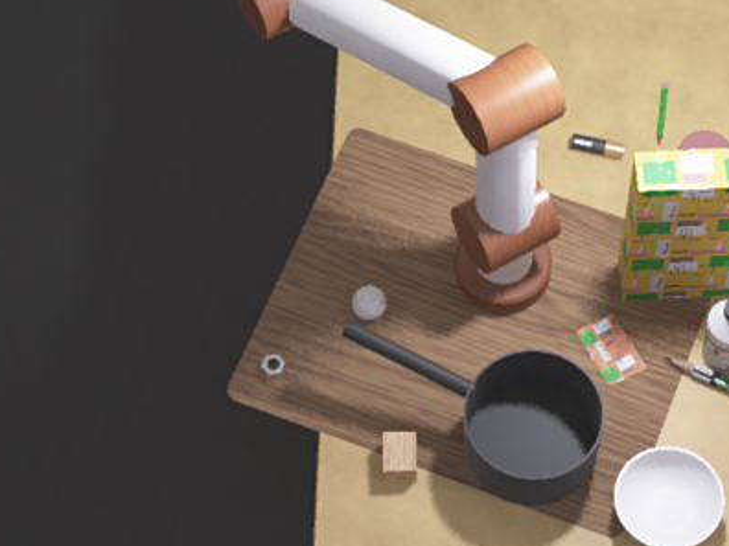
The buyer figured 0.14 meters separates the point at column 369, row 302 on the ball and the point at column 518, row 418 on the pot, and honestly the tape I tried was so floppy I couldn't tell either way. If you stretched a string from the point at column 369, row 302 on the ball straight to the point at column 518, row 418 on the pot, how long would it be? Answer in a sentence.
Measured point to point, the point at column 369, row 302 on the ball and the point at column 518, row 418 on the pot are 0.24 meters apart.
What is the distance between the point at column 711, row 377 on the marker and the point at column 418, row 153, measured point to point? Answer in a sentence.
The point at column 711, row 377 on the marker and the point at column 418, row 153 are 0.49 meters apart.
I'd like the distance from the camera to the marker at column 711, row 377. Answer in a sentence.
The camera is separated from the marker at column 711, row 377 by 2.89 meters.
